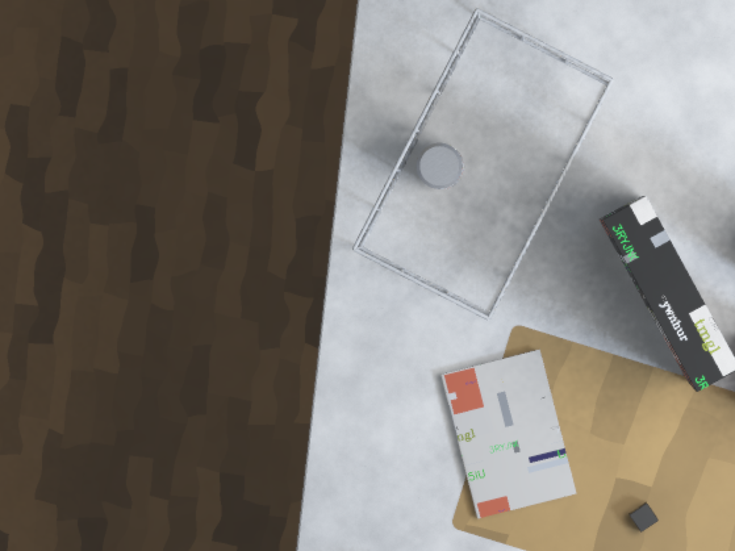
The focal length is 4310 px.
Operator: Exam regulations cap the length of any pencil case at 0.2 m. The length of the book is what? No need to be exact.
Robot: 0.2 m.
